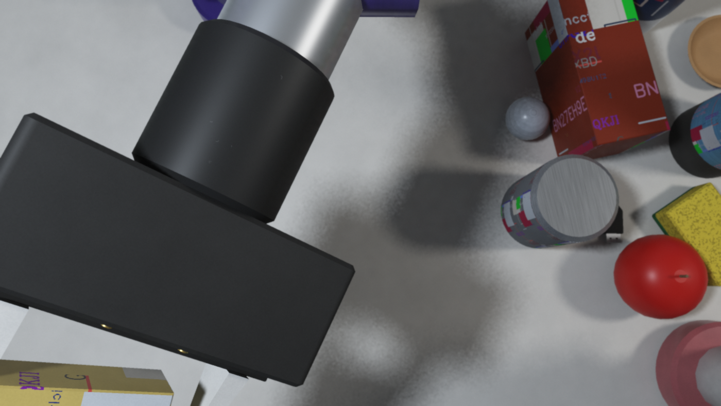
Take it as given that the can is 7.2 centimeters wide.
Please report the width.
7.2 centimeters.
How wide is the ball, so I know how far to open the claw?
4.2 centimeters.
